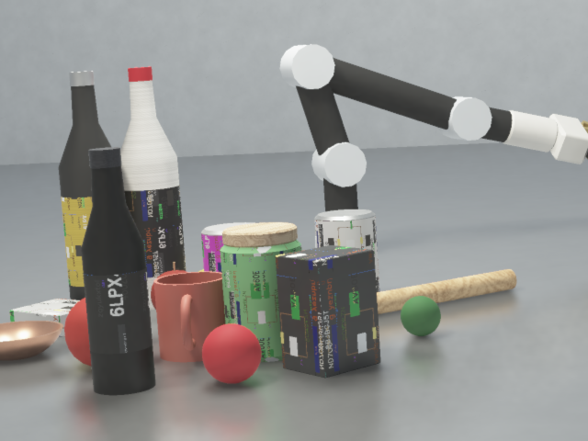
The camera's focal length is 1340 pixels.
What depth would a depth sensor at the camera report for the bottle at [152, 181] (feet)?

5.5

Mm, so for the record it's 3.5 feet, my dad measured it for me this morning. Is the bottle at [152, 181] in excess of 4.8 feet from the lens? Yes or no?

no

